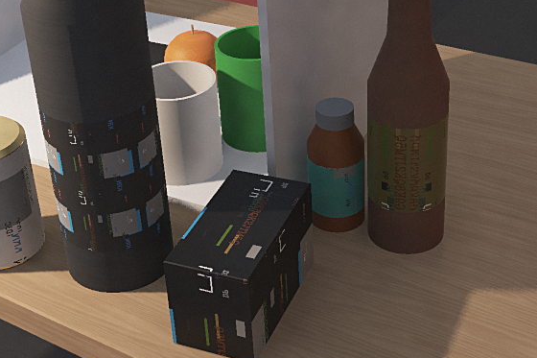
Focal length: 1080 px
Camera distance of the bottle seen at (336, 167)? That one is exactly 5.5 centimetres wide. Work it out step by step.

Physical size = 5.5 cm (from the question)
Endpoints: (308, 165), (363, 164)
Apparent size = √((363 − 308)² + (165 − 164)²) = 55 px
Distance from the camera = focal length × physical size ÷ apparent size = 1080 × 5.5 ÷ 55 = 108.0 cm
